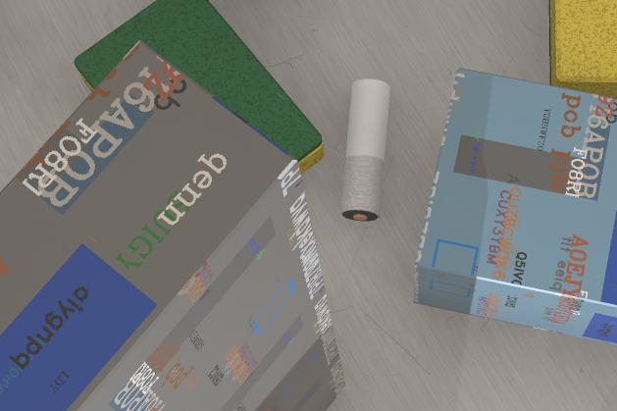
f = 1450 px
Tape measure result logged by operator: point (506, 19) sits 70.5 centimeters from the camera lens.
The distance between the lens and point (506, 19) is 70.5 centimeters.
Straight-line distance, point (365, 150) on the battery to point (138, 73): 31.2 centimeters.
